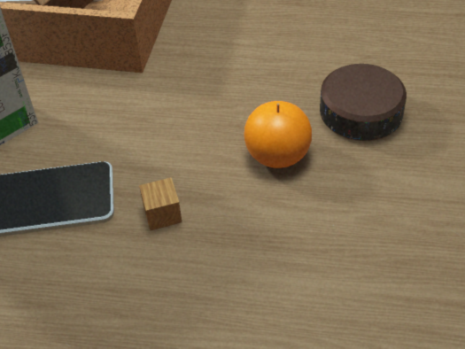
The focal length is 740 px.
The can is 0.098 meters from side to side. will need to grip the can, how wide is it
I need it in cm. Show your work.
Physical span = 9.8 cm, as given
Answer: 9.8 cm
